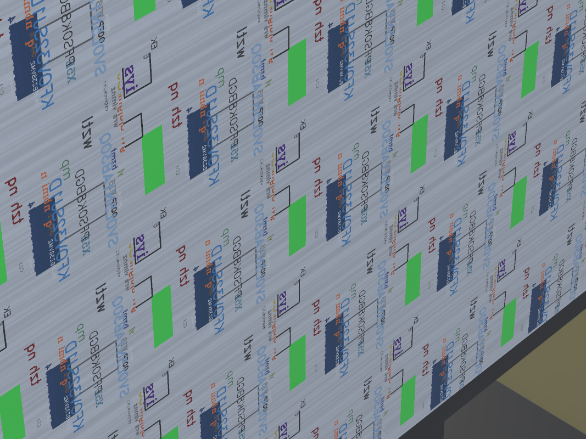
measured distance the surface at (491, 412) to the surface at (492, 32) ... 248 mm
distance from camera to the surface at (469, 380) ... 753 mm
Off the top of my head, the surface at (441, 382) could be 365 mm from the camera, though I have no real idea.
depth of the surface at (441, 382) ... 738 mm
